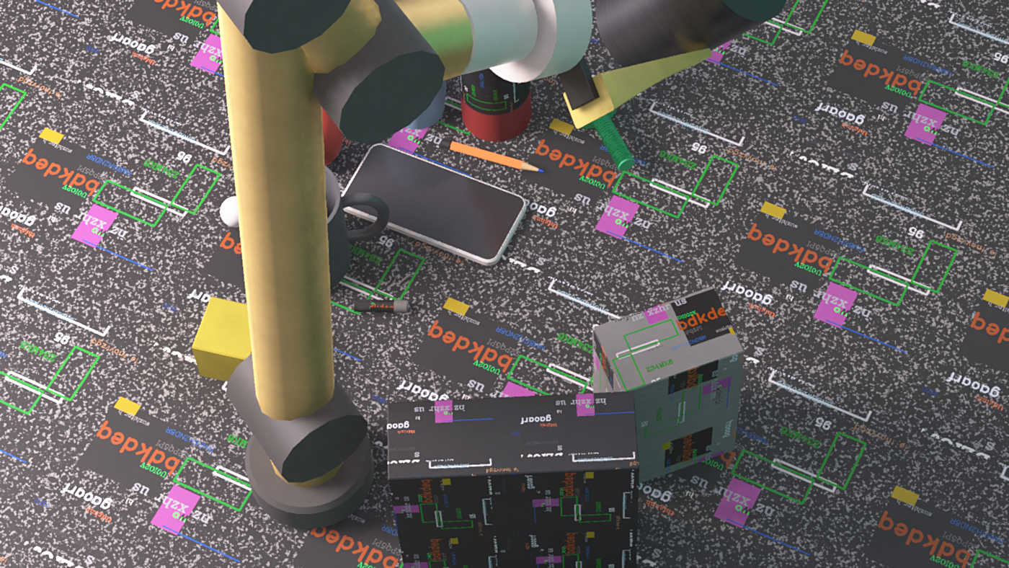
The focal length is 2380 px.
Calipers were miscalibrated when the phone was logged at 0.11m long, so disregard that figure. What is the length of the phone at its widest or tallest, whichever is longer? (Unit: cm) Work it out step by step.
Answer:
Depth ~ 199.4 cm
Edge pixels: (355, 173), (513, 234)
Apparent size = sqrt((513 - 355)**2 + (234 - 173)**2) = 169 px
True size = depth * apparent size / focal length = 199.4 * 169 / 2380 = 14.2 cm
